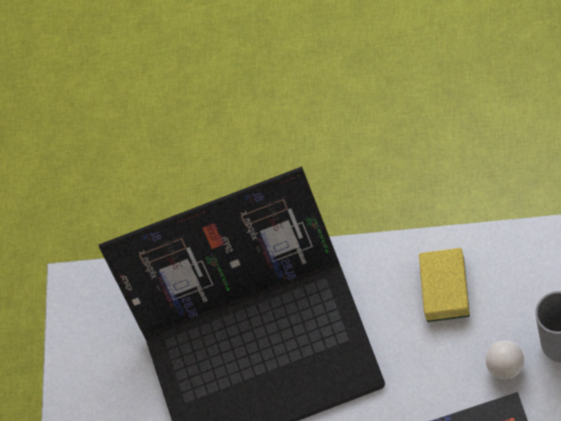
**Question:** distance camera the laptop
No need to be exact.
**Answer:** 289 cm

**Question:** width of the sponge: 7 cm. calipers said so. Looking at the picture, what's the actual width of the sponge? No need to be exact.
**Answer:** 7 cm

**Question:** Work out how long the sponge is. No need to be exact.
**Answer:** 12 cm

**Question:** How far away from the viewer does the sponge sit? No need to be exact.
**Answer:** 303 cm

